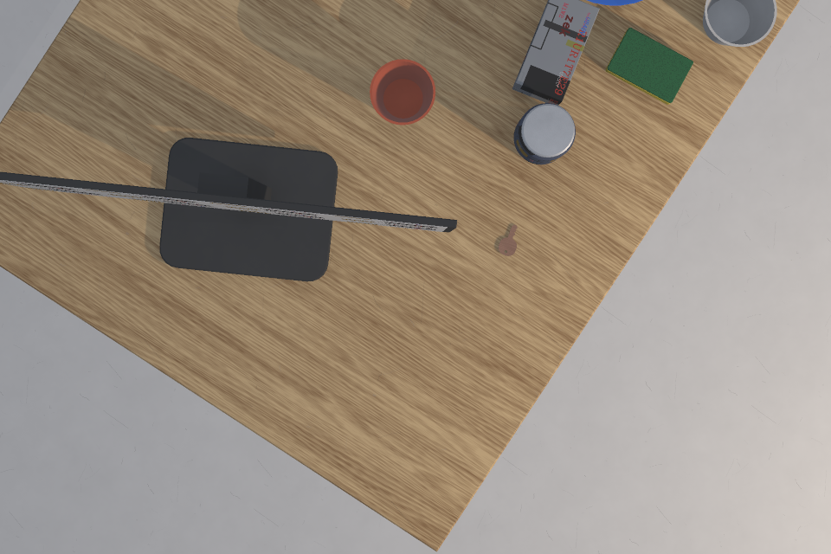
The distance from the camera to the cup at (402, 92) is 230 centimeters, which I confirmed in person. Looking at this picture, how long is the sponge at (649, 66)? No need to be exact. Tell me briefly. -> 11 centimeters end to end.
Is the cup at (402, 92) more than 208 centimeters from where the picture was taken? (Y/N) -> Y
